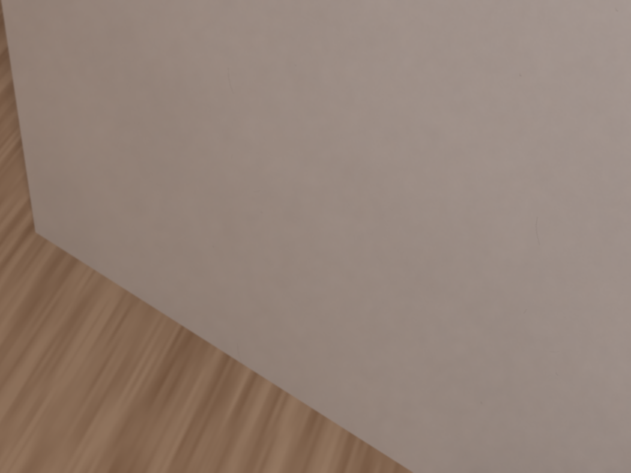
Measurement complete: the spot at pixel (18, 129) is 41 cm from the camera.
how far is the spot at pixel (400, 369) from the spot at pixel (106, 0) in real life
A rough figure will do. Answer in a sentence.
I get 10 cm.
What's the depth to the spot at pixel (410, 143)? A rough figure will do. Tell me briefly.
Depth: 25 cm.
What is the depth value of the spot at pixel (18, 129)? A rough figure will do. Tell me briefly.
From what you told me, 41 cm.
